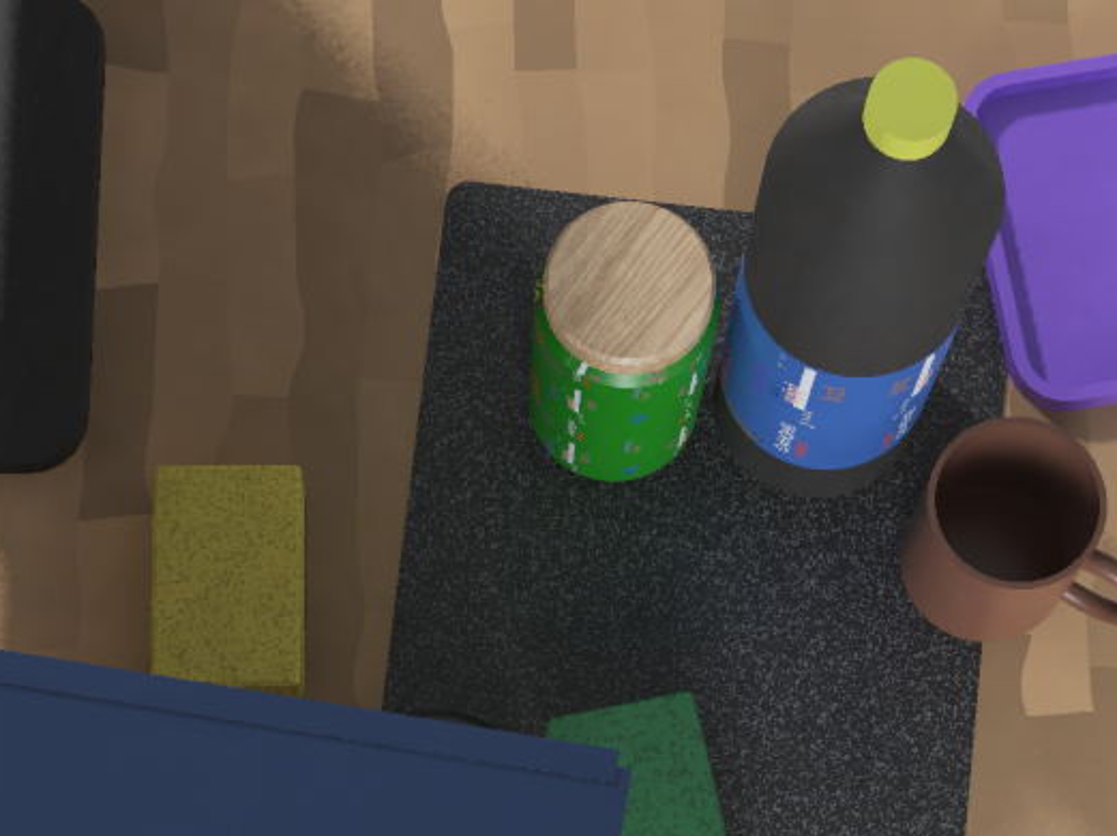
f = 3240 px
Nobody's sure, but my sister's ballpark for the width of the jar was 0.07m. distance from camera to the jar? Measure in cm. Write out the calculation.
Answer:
True size: about 7.0 cm
Endpoints: (532, 335), (710, 346)
Apparent size = sqrt((710 - 532)^2 + (346 - 335)^2) = 178 px
Depth = focal length * true size / apparent size = 3240 * 7.0 / 178 = 127.4 cm
